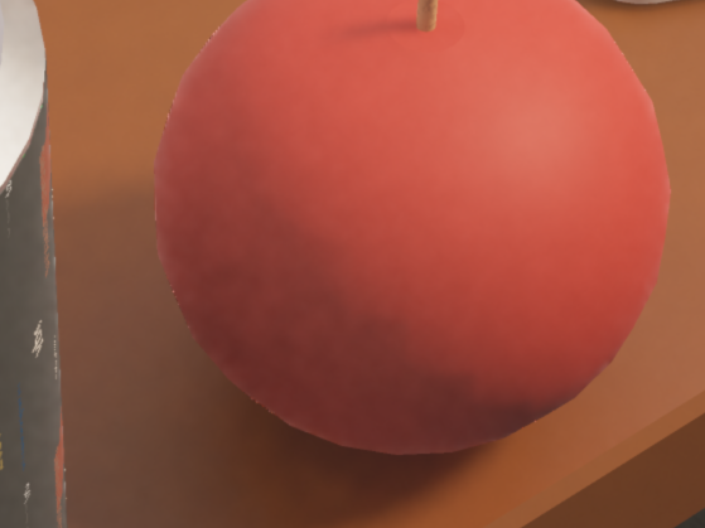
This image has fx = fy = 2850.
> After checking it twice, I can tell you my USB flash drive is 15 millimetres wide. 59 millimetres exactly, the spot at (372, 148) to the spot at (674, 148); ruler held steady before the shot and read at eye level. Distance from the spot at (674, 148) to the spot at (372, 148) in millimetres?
59 mm
